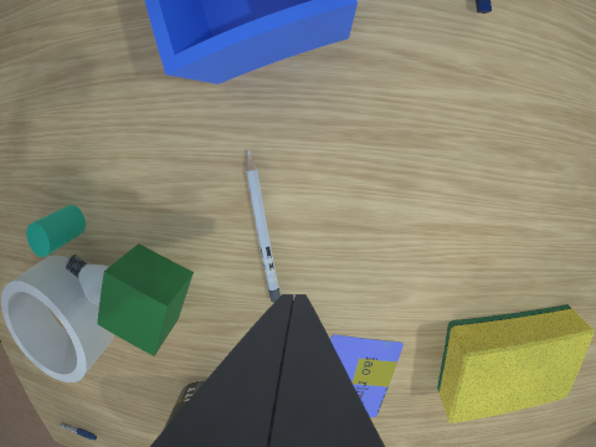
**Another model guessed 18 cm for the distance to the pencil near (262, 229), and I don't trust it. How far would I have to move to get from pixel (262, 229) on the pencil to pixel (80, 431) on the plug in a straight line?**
37 cm.

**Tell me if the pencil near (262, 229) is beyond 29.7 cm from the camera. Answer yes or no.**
No.

